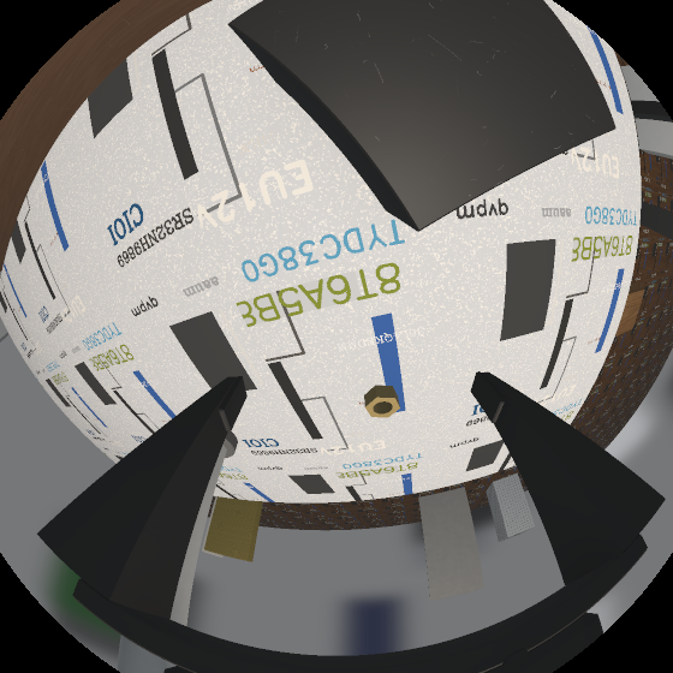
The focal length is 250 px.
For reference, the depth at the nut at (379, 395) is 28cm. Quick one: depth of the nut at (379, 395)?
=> 28cm.
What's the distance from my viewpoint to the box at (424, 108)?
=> 7cm.
